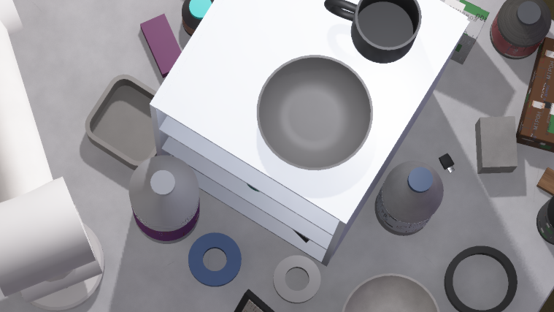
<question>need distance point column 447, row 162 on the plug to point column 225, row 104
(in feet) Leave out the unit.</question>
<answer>2</answer>
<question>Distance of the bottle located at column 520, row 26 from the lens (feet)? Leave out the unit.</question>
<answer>11</answer>
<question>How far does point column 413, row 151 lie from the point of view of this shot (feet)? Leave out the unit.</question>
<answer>12</answer>
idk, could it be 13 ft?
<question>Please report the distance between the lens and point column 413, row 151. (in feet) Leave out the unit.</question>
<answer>12</answer>
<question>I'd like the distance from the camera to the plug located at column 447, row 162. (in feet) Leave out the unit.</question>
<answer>12</answer>
